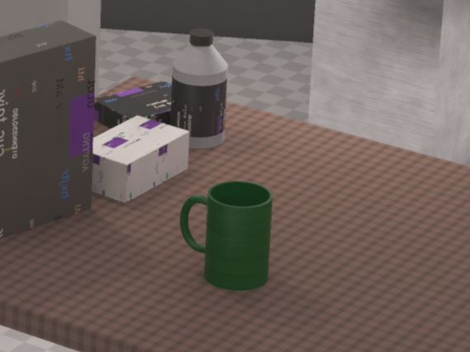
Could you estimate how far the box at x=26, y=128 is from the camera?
Looks like 3.09 m.
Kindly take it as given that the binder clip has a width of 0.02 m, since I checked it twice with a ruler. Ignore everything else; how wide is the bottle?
That'd be about 0.07 m.
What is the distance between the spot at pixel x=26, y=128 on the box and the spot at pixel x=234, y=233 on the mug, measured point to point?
approx 0.28 m
